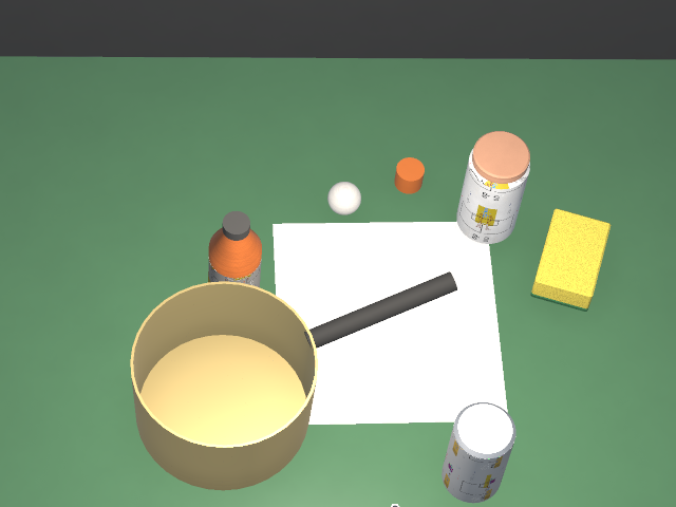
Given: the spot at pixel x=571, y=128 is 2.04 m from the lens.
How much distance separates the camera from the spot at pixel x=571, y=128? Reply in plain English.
Relative to the camera, the spot at pixel x=571, y=128 sits at a depth of 2.04 m.
